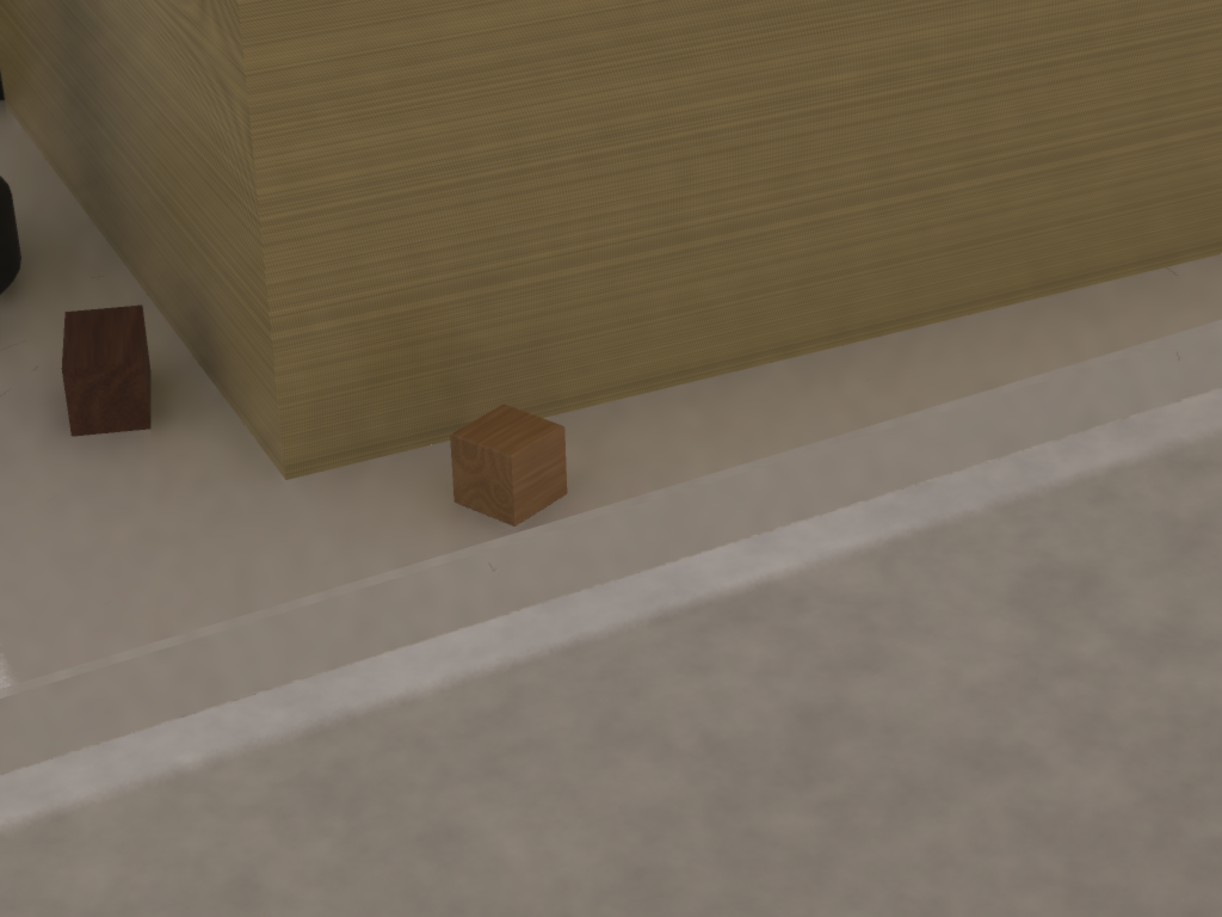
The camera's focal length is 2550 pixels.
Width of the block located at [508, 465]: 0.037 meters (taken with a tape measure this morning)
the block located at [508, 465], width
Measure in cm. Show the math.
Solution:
Real span = 3.7 cm (given)
Answer: 3.7 cm
